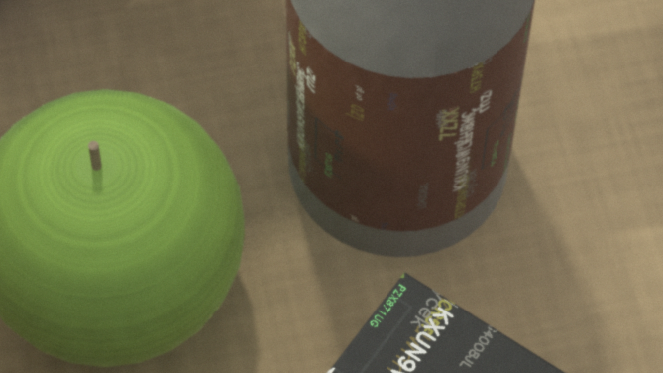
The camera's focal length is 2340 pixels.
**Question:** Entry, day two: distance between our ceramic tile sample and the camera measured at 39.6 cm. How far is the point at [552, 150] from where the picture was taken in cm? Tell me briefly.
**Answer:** Close to 63.9 cm.

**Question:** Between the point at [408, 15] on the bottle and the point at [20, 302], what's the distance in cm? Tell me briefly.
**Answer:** approx 12.2 cm

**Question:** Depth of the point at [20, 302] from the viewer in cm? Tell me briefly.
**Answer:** Approximately 56.6 cm.

